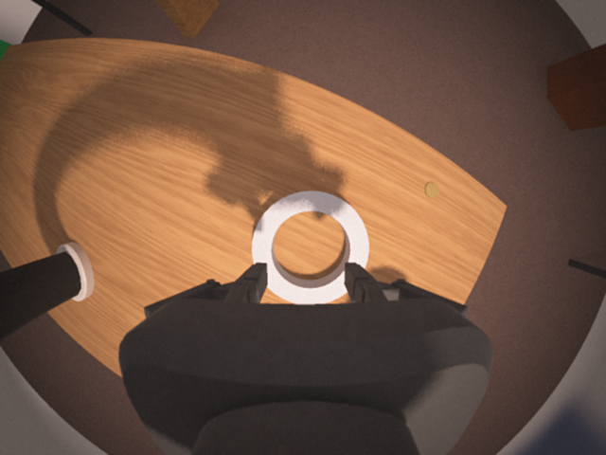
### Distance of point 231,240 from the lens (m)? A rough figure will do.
0.25 meters.

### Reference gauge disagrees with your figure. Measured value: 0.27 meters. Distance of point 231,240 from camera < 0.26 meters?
No.

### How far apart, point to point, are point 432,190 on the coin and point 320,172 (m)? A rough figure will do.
0.14 meters.

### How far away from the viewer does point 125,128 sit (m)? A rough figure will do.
0.25 meters.

